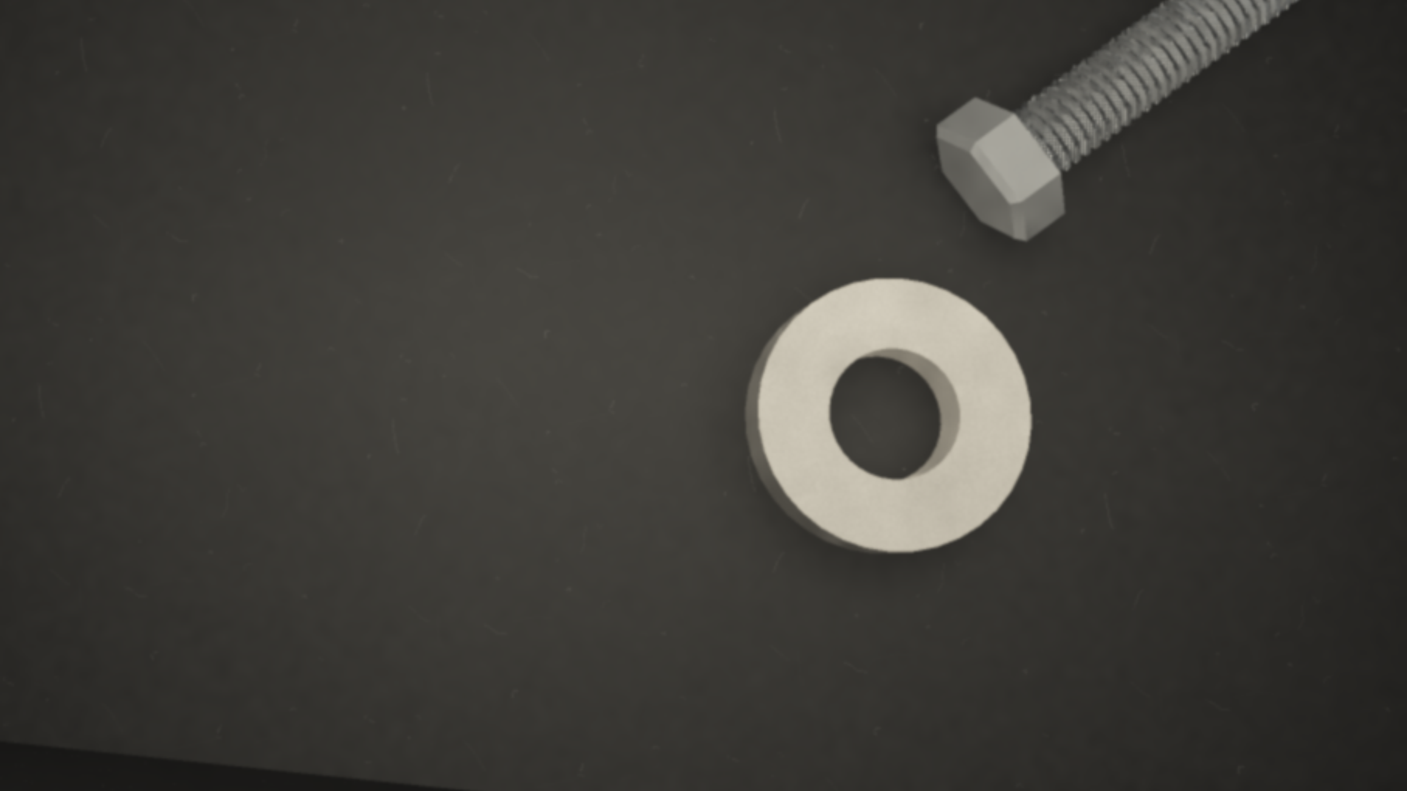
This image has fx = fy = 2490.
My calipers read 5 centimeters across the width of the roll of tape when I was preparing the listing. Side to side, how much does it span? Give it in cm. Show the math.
Actual size ≈ 5.0 cm (from the question)
Answer: 5.0 cm
